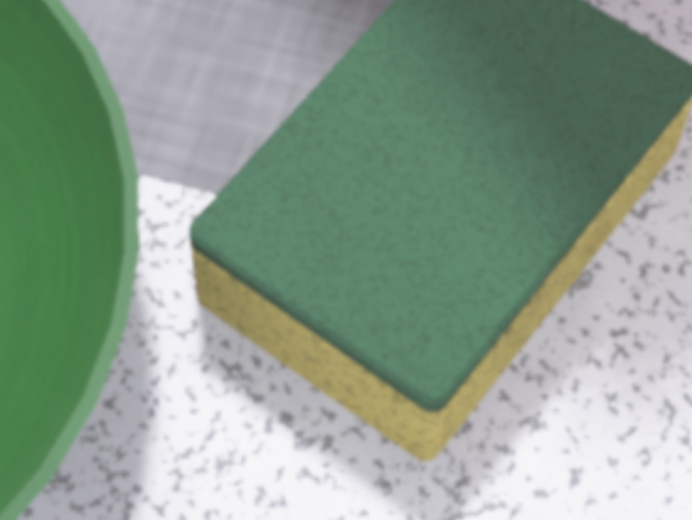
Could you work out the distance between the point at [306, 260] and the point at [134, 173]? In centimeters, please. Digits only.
3.9
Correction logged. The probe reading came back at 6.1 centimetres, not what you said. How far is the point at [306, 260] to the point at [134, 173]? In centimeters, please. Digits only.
6.1
